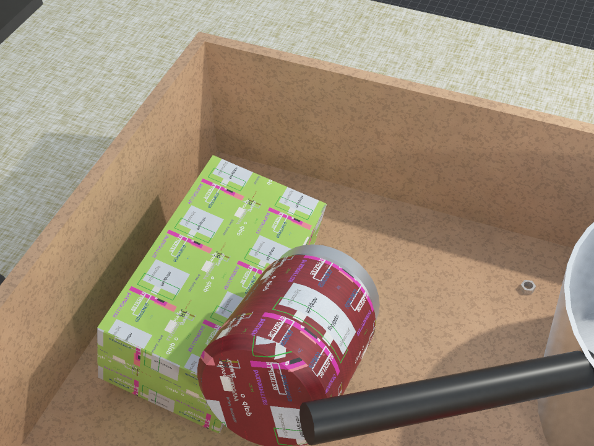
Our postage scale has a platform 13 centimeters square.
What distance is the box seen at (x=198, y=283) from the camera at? About 62 centimeters
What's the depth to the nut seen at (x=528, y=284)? About 70 centimeters
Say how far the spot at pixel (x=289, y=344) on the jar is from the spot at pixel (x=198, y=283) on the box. About 13 centimeters
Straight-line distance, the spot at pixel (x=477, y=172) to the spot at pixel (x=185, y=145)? About 23 centimeters
